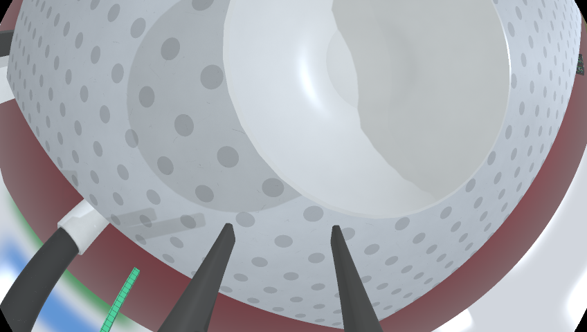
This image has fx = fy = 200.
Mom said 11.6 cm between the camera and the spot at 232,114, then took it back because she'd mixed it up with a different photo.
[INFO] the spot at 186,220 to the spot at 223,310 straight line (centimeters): 179.8
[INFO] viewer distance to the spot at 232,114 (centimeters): 15.6
